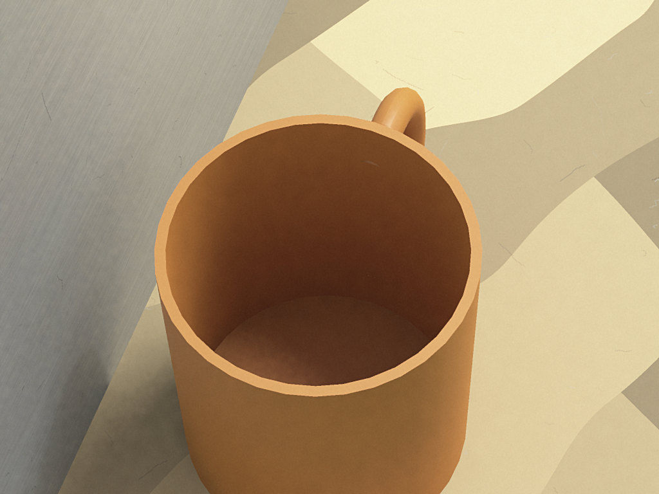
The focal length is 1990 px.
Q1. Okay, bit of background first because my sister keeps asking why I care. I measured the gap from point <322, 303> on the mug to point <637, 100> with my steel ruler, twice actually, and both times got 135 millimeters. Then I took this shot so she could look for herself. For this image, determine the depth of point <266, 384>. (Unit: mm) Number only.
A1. 516

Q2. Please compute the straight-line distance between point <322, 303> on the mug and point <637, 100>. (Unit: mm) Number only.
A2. 135

